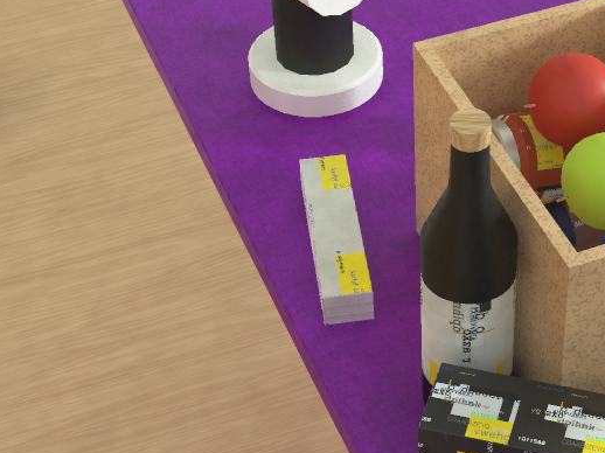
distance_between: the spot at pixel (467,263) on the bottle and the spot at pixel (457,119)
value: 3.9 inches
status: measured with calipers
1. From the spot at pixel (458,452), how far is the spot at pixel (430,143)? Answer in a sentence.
The straight-line distance between the spot at pixel (458,452) and the spot at pixel (430,143) is 10.2 inches.
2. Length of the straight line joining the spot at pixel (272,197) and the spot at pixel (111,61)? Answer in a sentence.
The 3D distance between the spot at pixel (272,197) and the spot at pixel (111,61) comes to 60.7 inches.
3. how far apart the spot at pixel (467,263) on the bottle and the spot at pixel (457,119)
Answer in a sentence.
The segment joining the spot at pixel (467,263) on the bottle and the spot at pixel (457,119) has a length of 3.9 inches.
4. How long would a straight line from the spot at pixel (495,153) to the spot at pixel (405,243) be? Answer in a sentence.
A string stretched from the spot at pixel (495,153) to the spot at pixel (405,243) would measure 9 inches.
